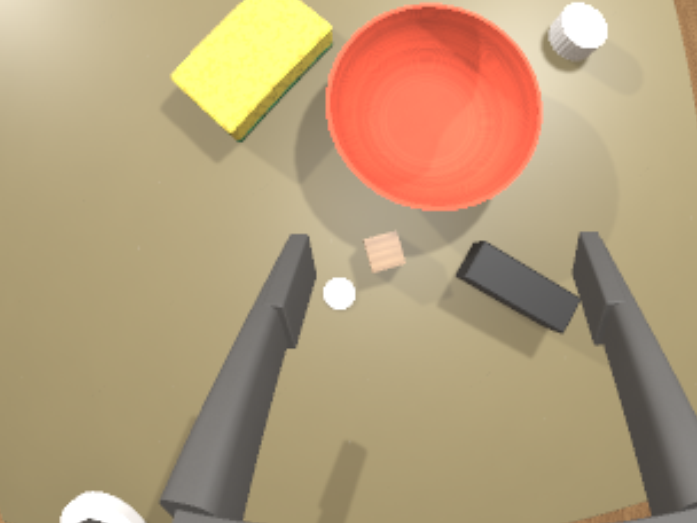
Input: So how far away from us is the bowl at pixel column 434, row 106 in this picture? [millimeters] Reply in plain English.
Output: 352 mm from the camera.
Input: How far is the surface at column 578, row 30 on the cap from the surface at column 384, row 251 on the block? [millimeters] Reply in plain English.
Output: About 231 mm.
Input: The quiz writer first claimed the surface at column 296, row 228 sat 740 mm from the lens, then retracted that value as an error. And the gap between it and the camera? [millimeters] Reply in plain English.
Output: It's about 359 mm away.
